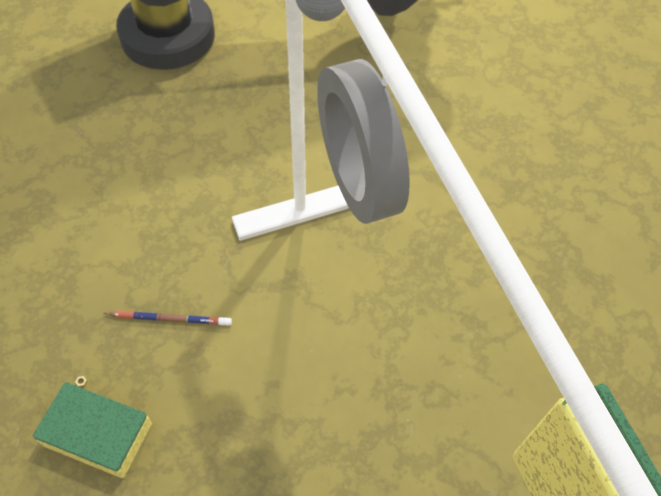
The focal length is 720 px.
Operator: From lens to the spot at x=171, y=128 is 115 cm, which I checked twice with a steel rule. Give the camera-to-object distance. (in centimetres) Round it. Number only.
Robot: 115
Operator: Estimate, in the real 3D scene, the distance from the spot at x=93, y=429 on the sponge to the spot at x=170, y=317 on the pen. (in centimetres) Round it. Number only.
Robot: 18
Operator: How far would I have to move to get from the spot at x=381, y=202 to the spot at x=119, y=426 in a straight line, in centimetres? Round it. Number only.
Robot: 48
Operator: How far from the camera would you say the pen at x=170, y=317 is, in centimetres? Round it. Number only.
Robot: 96
